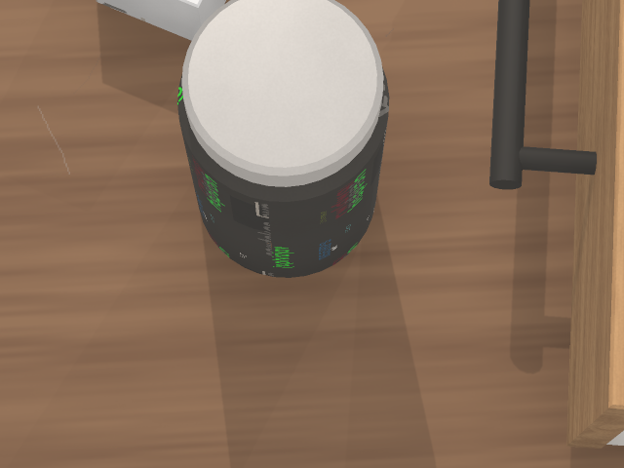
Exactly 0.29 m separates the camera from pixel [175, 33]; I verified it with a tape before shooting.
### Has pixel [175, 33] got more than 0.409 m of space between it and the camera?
no

